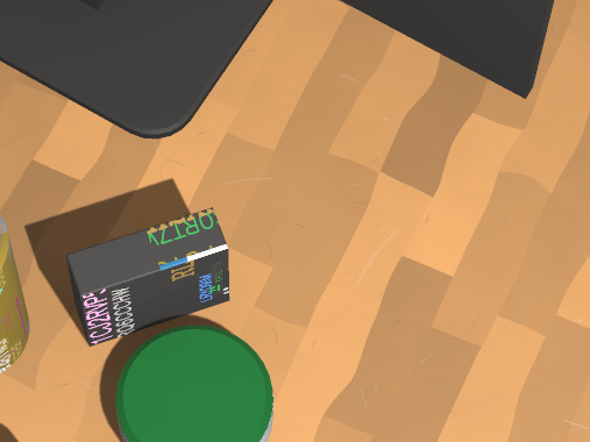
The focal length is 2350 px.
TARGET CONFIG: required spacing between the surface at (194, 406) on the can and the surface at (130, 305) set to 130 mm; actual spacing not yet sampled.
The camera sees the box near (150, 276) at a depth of 1244 mm.
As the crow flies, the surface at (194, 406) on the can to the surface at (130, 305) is 66 mm.
